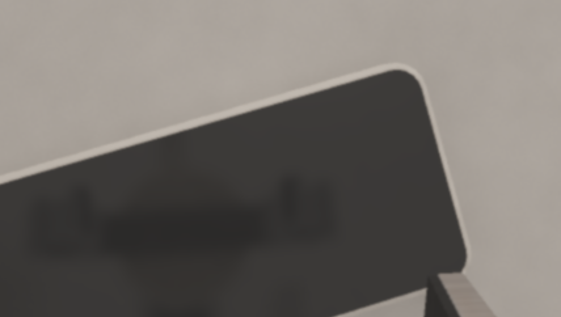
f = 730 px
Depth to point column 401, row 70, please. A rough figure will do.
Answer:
Approx. 9 in.
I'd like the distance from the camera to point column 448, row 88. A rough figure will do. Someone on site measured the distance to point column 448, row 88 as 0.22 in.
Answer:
About 9 in, going by the photo. Is 0.22 in a typo?
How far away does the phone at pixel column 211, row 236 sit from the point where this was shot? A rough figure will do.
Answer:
Approx. 9 in.
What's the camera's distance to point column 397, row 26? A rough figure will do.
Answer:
Approx. 9 in.
